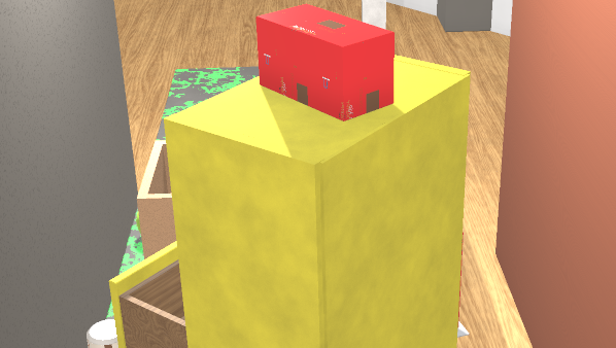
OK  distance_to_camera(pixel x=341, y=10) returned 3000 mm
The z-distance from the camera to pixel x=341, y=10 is 3000 mm.
